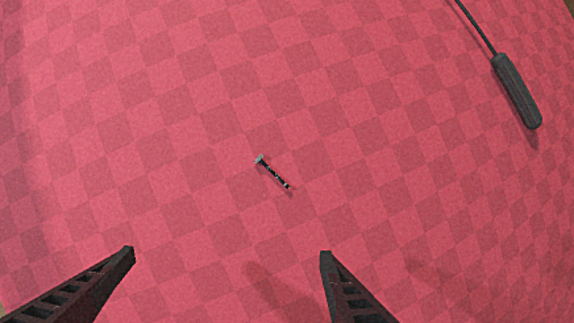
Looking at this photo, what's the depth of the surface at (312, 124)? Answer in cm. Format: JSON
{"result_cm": 20.6}
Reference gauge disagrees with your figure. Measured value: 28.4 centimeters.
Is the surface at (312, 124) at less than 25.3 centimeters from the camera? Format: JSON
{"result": false}
